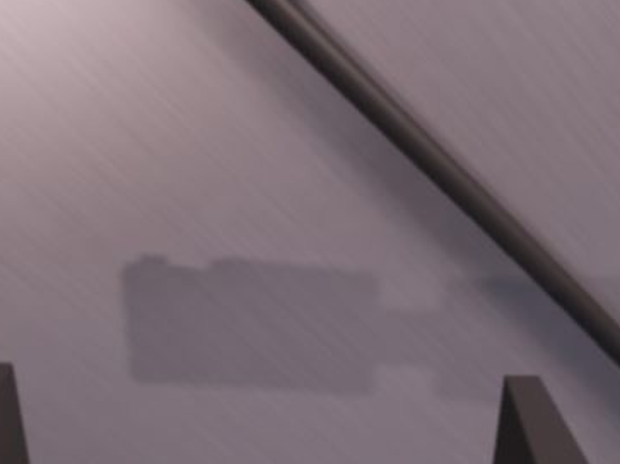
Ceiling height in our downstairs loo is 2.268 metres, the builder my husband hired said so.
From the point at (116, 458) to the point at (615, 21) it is 0.127 metres.
